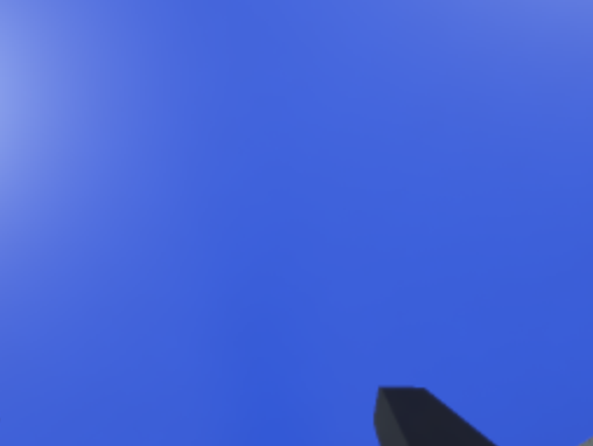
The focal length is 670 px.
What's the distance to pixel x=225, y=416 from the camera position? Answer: 35.8 cm
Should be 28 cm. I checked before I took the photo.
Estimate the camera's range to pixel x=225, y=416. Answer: 28 cm
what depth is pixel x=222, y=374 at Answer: 27 cm
